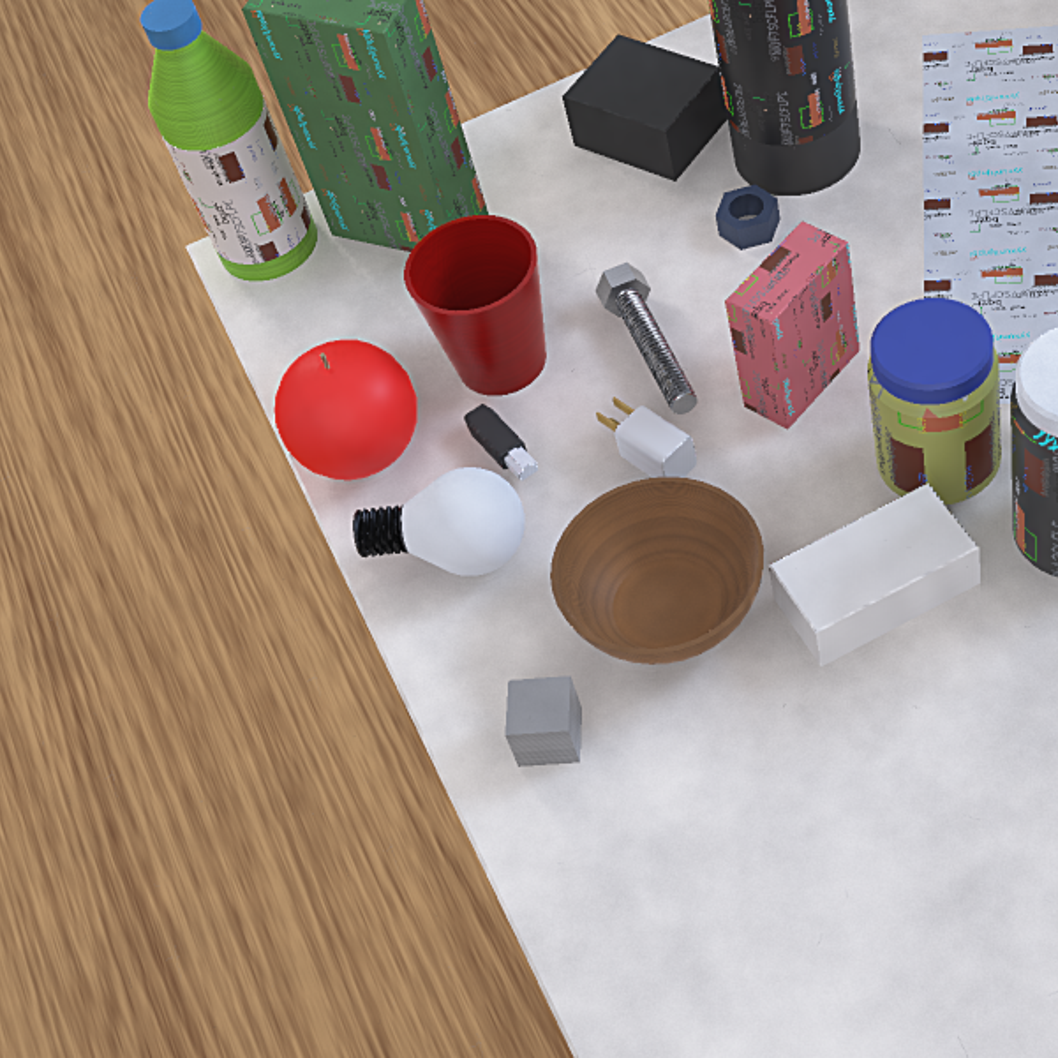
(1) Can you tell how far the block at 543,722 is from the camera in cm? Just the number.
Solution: 95
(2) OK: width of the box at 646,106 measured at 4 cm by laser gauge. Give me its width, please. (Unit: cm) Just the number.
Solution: 4
